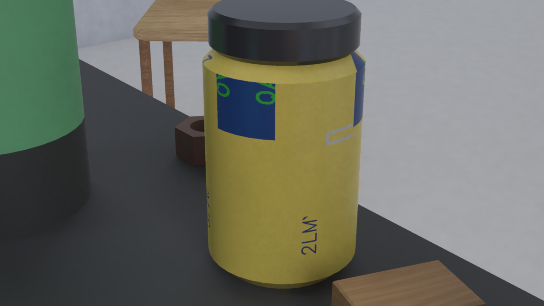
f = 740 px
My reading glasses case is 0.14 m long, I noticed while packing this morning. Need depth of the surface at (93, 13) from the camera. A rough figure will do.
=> Somewhere near 3.45 m.
